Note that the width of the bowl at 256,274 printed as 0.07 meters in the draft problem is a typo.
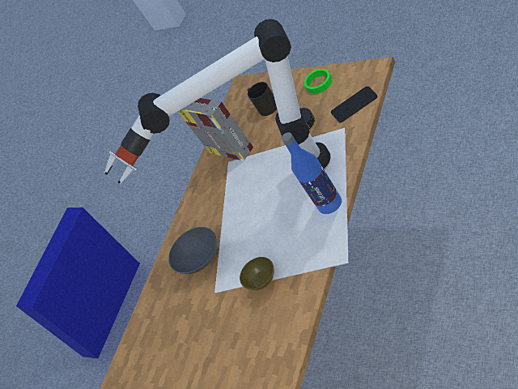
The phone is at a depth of 2.45 meters.
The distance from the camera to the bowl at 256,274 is 2.21 meters.
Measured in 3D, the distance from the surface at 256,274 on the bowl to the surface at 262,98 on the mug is 0.65 meters.
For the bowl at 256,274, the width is 0.09 meters.
